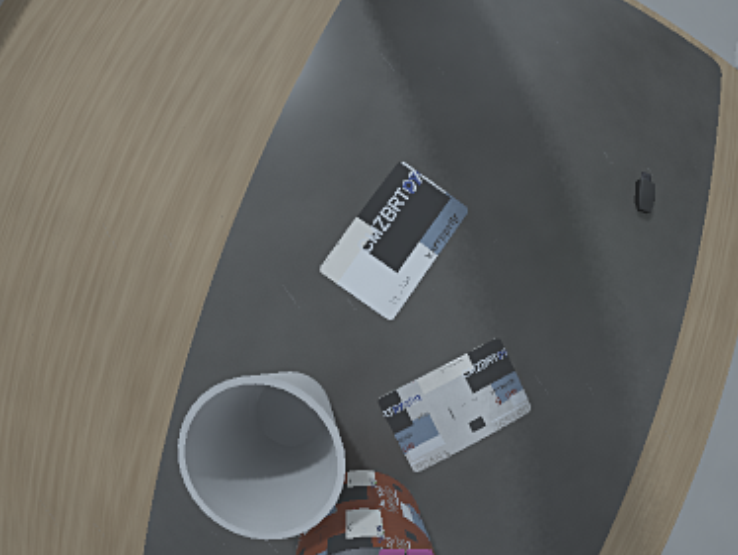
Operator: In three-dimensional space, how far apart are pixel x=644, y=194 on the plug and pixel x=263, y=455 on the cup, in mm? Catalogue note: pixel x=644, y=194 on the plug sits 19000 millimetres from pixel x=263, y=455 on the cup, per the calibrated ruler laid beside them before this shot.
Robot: 19000 millimetres can't be right. It looks like about 302 millimetres.
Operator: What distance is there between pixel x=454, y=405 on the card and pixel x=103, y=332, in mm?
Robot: 234 millimetres.
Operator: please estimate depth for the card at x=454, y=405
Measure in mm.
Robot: 275 millimetres.
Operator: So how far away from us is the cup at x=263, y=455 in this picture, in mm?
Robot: 241 millimetres.
